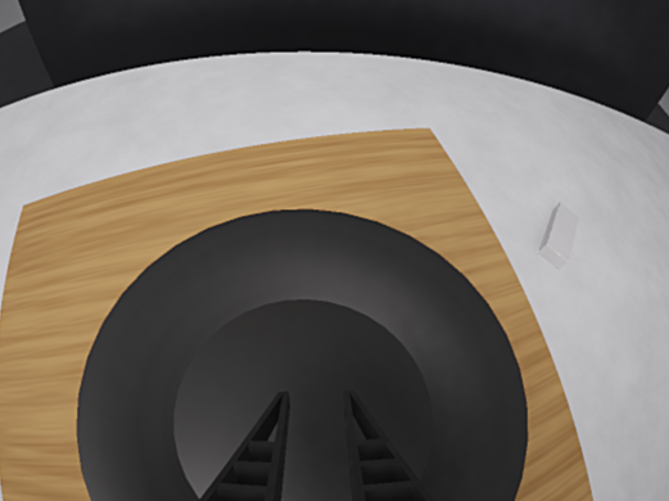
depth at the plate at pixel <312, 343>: 16.9 cm
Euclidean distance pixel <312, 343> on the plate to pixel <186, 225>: 11 cm
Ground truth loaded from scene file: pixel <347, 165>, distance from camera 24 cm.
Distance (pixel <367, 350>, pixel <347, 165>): 13.3 cm
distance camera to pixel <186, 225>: 20.1 cm
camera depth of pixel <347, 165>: 24 cm
